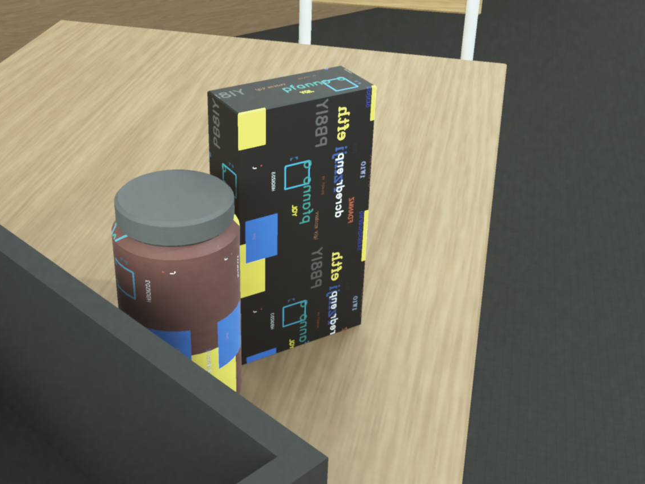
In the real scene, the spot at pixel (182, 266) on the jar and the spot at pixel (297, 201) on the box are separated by 10 centimeters, point to point.
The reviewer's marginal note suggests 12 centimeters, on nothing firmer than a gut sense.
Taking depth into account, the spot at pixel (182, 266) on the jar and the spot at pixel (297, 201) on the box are 10 centimeters apart.
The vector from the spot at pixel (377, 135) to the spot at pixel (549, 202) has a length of 196 centimeters.
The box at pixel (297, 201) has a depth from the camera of 57 centimeters.
